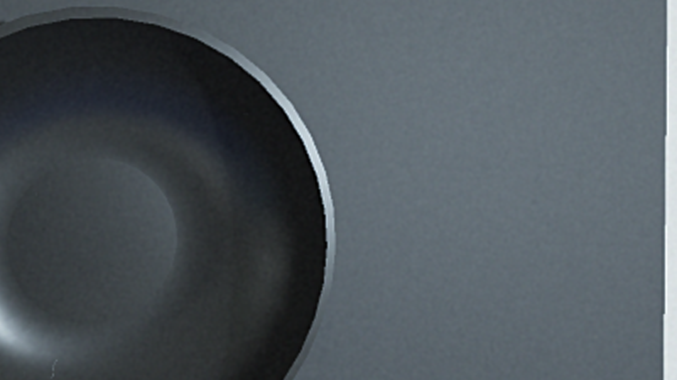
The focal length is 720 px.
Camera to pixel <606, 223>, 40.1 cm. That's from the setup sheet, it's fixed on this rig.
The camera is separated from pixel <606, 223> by 40.1 cm.
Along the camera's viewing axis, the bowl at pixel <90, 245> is 26.3 cm out.
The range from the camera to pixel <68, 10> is 21.5 cm.
